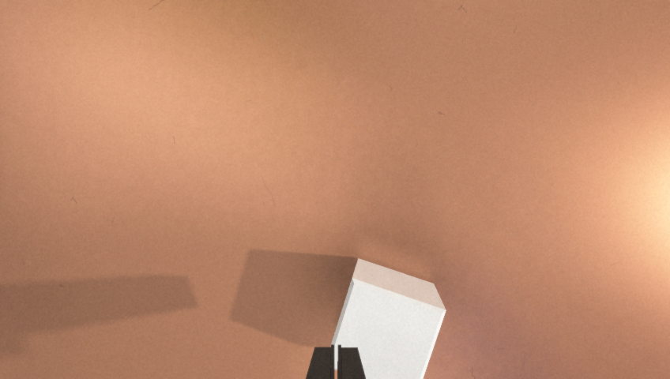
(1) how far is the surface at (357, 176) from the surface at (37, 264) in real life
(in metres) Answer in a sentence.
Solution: That's roughly 0.162 m.
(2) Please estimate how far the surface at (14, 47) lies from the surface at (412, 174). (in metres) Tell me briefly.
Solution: About 0.198 m, straight-line.
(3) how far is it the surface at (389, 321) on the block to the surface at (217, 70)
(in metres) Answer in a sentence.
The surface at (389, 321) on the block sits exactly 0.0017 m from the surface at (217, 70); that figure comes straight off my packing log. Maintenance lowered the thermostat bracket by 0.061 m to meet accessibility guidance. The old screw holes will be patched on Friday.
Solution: It looks closer to 0.127 m, so I'd double-check that 0.0017 m.
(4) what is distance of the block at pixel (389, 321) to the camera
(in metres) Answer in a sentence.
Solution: The camera is 0.123 m from the block at pixel (389, 321).
